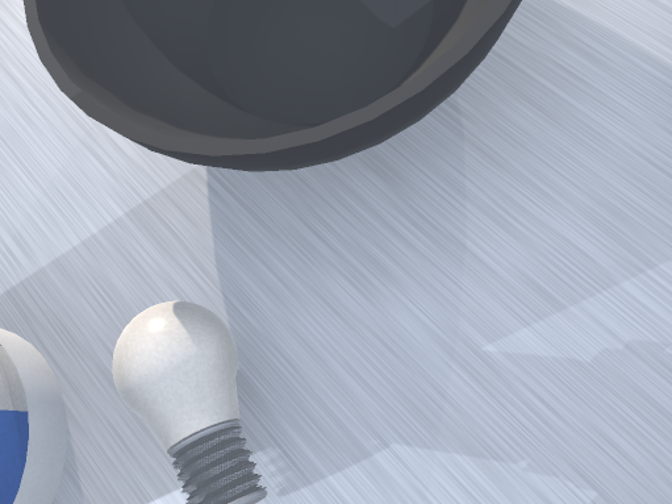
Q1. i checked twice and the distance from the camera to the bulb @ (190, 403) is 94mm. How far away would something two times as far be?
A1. 188mm

